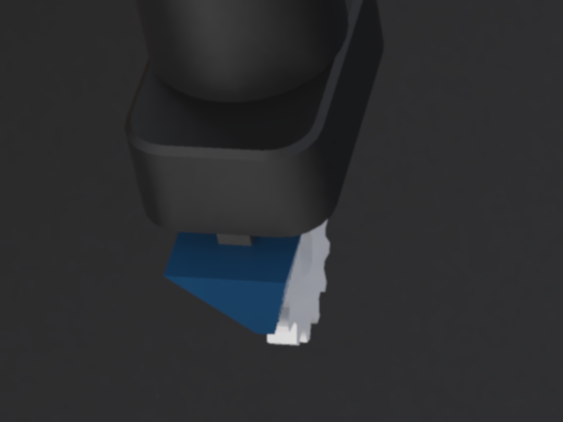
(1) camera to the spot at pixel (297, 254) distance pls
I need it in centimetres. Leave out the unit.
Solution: 106.3
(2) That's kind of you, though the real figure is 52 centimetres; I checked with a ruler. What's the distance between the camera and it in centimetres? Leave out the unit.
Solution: 52
